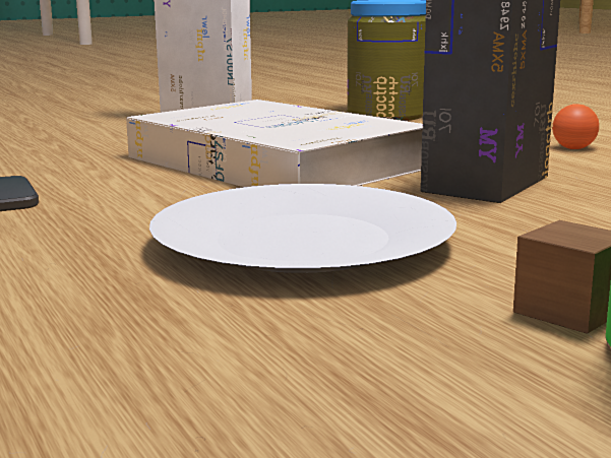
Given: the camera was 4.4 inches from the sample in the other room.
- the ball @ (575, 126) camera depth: 29.8 inches.
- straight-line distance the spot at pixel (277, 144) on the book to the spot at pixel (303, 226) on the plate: 4.3 inches.
